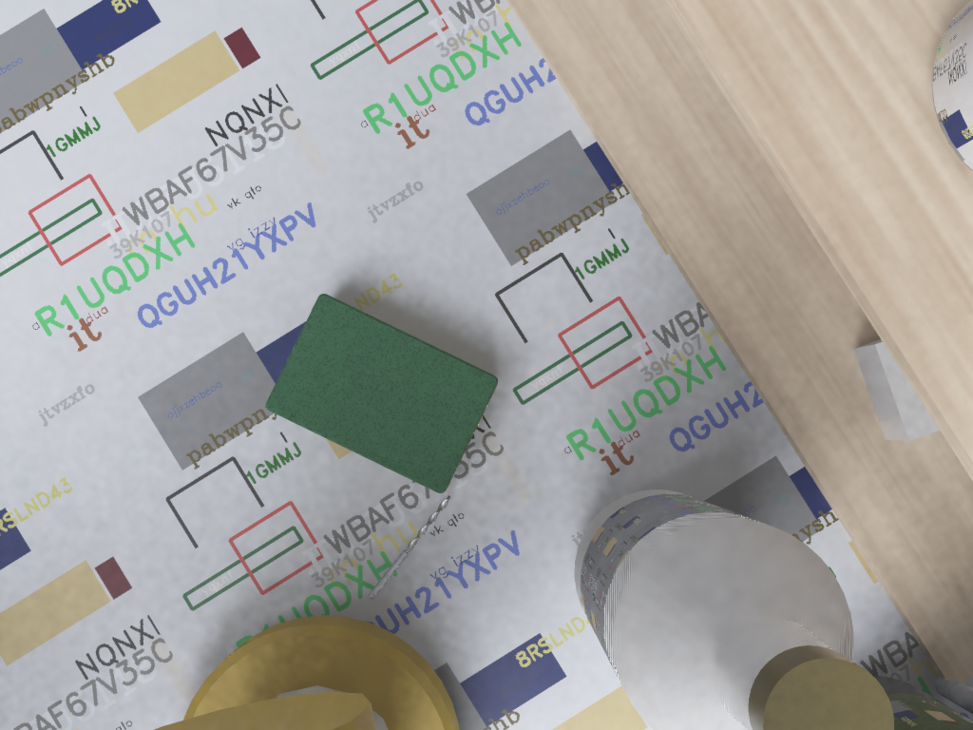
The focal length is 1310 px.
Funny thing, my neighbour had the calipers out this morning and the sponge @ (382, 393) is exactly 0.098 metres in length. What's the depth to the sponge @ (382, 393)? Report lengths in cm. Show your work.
Real size ~ 9.8 cm (from the question)
Opposite edges: (292, 349), (471, 436)
Apparent size = sqrt((471 - 292)**2 + (436 - 349)**2) = 199 px
Depth = focal length * real size / apparent size = 1310 * 9.8 / 199 = 64.5 cm
